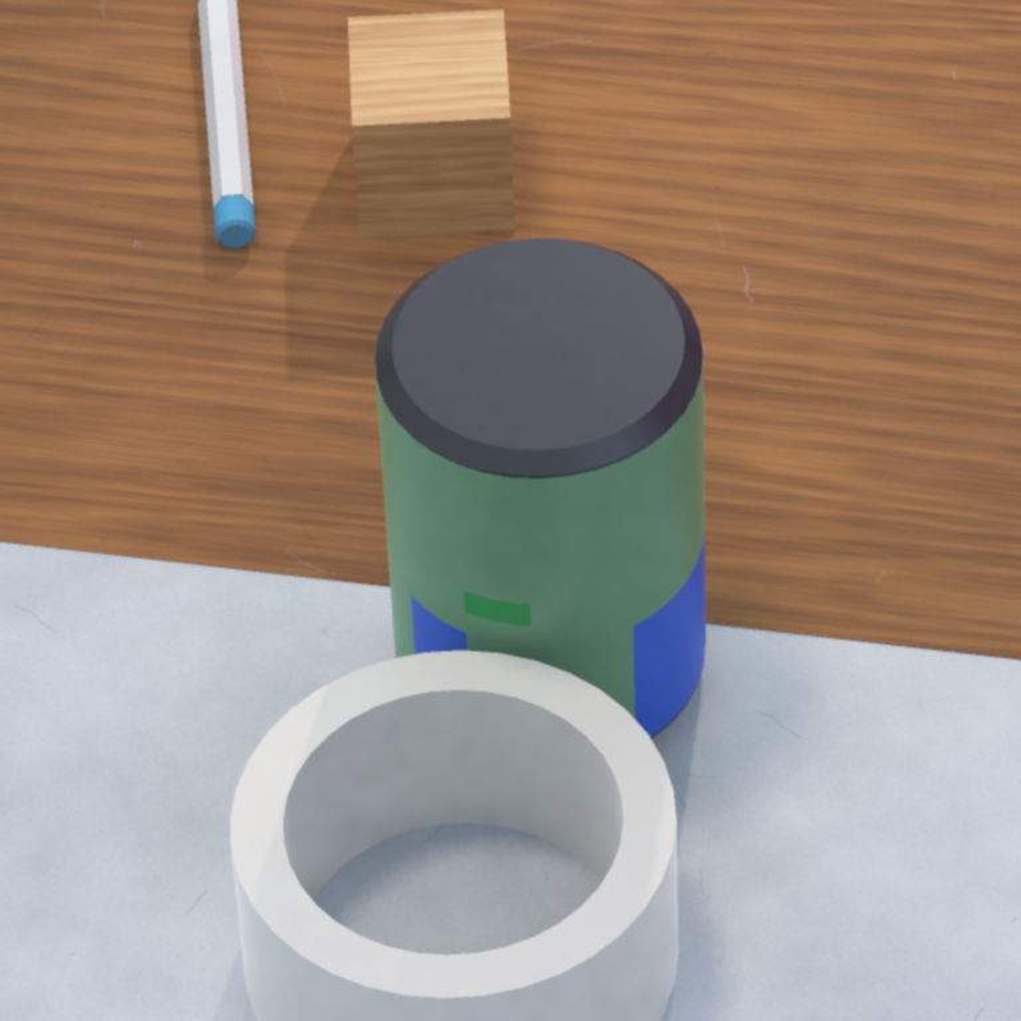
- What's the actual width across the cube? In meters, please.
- 0.04 meters
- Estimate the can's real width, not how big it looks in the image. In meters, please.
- 0.07 meters
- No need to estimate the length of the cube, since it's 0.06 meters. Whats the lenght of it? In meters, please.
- 0.06 meters
